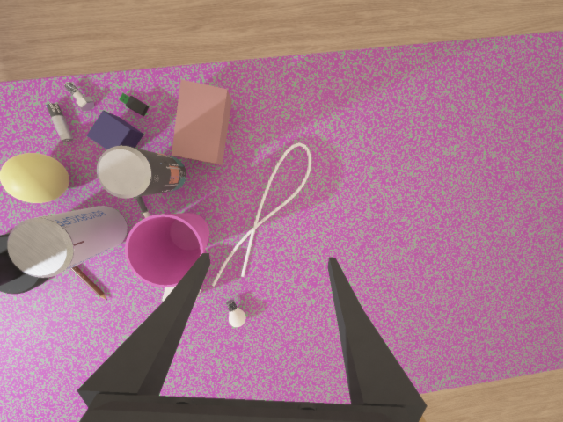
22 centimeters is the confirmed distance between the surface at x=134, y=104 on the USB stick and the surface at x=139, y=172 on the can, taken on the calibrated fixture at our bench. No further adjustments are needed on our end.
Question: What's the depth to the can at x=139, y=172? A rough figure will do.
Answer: 34 centimeters

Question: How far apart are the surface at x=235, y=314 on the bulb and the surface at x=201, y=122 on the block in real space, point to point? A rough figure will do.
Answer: 38 centimeters

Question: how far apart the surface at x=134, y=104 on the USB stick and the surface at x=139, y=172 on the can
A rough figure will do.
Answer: 22 centimeters

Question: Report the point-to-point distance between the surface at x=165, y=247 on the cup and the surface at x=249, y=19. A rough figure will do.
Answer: 161 centimeters

